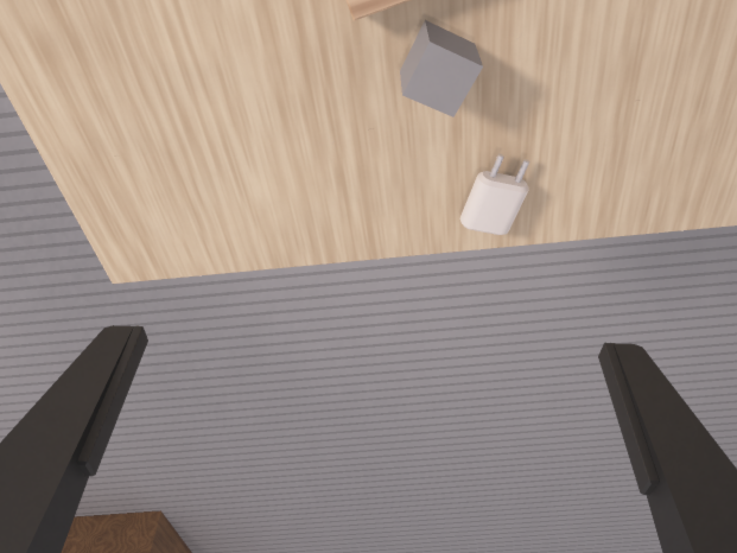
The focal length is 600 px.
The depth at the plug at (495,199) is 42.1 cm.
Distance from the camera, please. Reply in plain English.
42.1 cm, going by the figure you gave.
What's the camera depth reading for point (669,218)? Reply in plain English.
45.5 cm from the camera.
